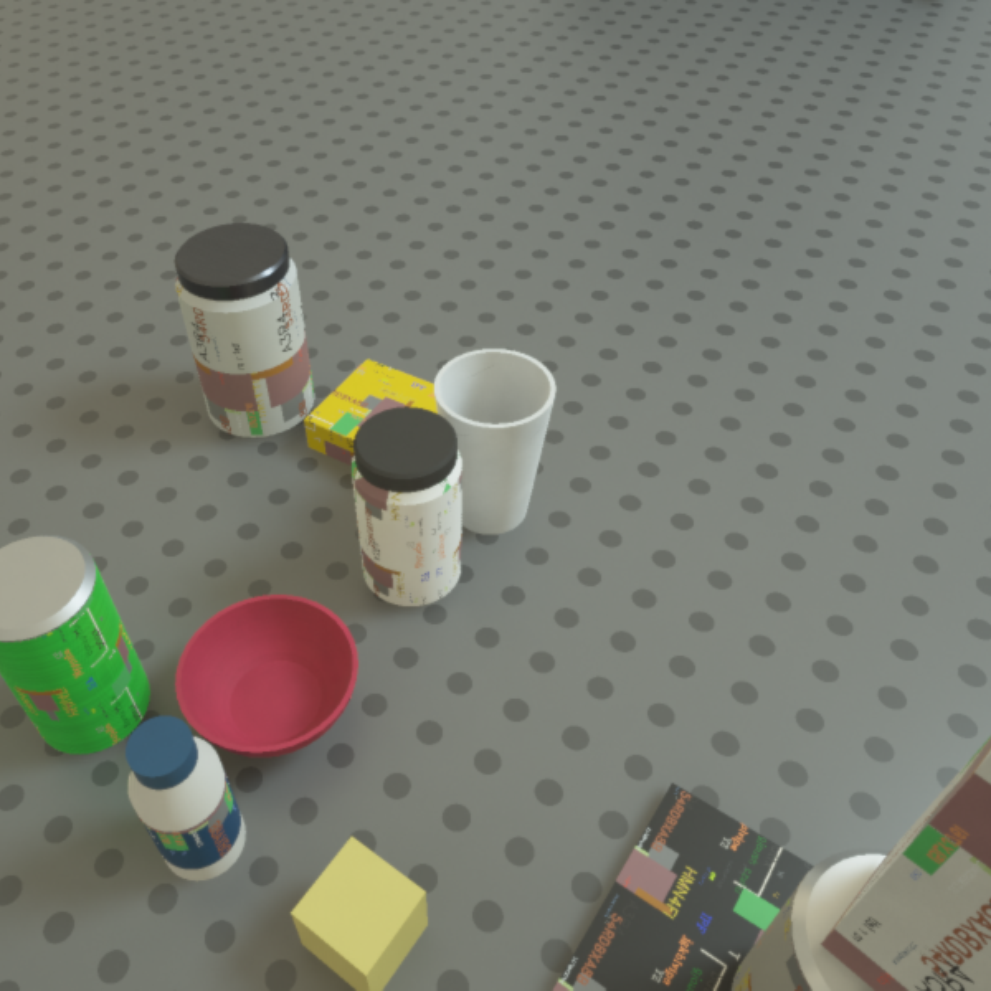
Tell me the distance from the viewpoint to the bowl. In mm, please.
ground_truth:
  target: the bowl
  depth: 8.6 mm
That 8.6 mm doesn't fit this picture. I'd estimate 548 mm.

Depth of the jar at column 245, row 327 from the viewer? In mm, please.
617 mm

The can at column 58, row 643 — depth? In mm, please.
447 mm

